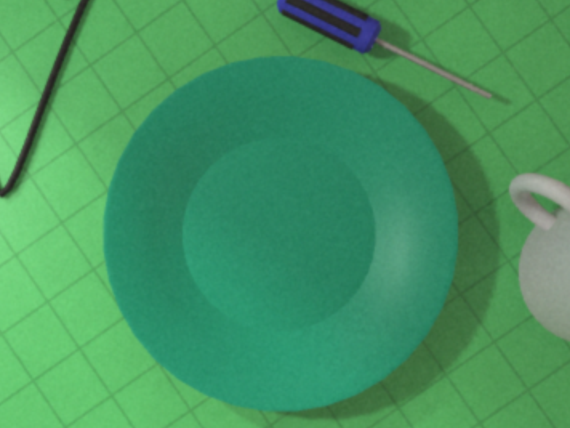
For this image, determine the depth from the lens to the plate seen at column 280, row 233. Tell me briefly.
It's roughly 44.2 centimetres from the lens.
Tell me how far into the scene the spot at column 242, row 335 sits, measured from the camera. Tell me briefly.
Looks like 43.5 centimetres.
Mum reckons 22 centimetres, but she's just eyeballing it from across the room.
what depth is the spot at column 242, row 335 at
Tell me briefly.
Around 43.5 centimetres.
